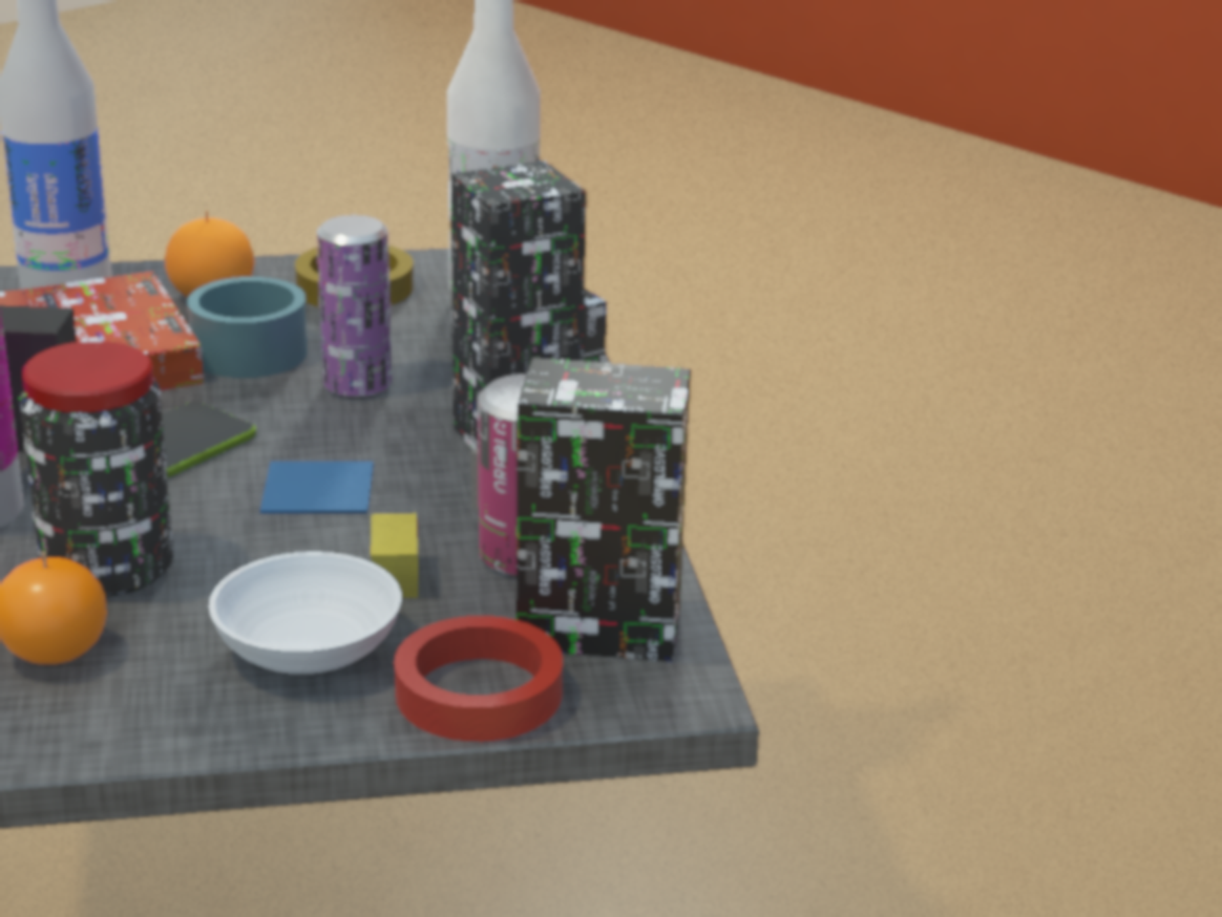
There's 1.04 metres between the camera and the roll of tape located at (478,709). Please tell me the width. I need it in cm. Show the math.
Distance ≈ 104.0 cm, as given
Opposite edges: (396, 678), (560, 678)
Apparent size = 560 - 396 = 164 px
Focal length ≈ 2090 px
Real size = distance × apparent size / focal length = 104.0 × 164 / 2090 = 8.2 cm
